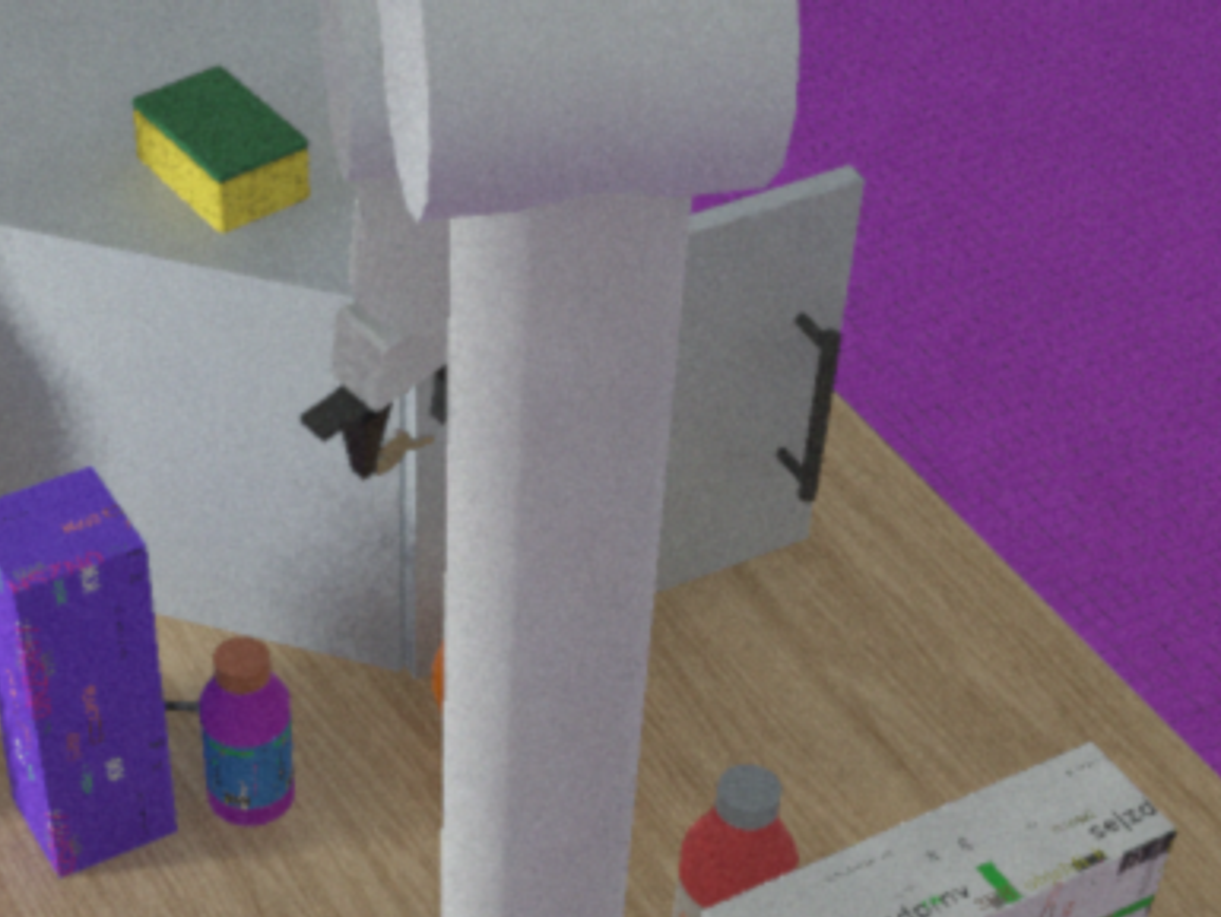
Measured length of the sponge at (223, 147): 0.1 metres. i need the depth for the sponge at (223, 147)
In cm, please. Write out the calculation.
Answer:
True span = 10.0 cm, as given
Opposite edges: (157, 89), (286, 206)
Span in pixels = √((286 − 157)² + (206 − 89)²) = 174 px
Focal length ≈ 2530 px
Depth = focal length × true span / span in pixels = 2530 × 10.0 / 174 = 145.4 cm
